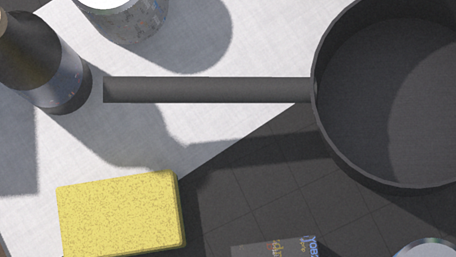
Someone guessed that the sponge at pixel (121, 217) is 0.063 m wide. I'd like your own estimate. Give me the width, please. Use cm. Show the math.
Distance ≈ 93.2 cm
Edges: (114, 178), (126, 256)
Apparent span = √((126 - 114)² + (256 - 178)²) = 79 px
Focal length ≈ 1080 px
Physical span = distance × apparent span / focal length = 93.2 × 79 / 1080 = 6.8 cm
